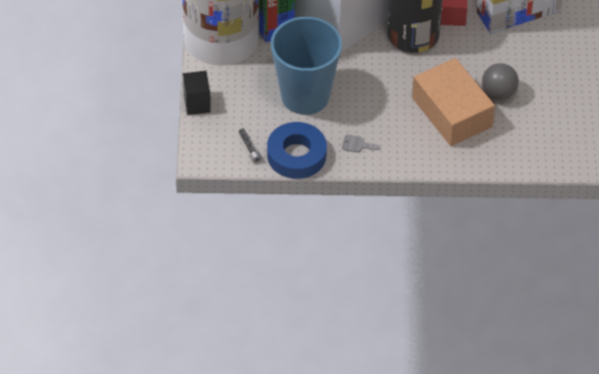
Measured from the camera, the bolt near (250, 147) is 2.85 m away.
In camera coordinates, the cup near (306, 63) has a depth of 2.91 m.
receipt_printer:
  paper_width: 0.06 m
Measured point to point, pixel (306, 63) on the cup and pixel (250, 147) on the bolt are 0.13 m apart.
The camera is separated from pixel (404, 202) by 3.75 m.
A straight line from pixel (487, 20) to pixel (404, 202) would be 0.82 m long.
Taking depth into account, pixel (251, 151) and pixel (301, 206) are 0.9 m apart.
